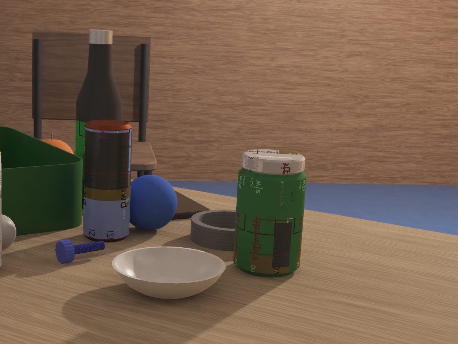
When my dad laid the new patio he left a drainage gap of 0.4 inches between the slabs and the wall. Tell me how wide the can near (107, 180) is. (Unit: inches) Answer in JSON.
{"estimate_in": 2.1}
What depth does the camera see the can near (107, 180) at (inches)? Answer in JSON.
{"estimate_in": 34.2}
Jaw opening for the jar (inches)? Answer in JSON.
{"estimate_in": 2.7}
